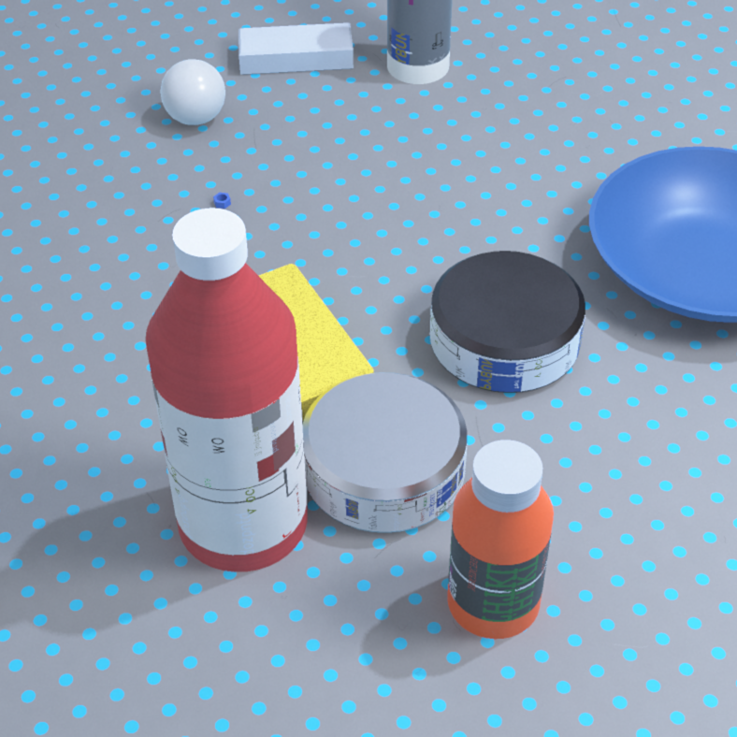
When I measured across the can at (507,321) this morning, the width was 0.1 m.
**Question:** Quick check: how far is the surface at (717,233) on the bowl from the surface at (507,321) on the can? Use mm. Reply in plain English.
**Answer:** 209 millimetres

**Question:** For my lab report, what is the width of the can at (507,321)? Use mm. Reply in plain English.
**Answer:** 100 millimetres

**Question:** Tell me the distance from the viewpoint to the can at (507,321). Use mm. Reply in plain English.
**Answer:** The depth is 929 millimetres.

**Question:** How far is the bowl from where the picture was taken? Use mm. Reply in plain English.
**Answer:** 1036 millimetres.

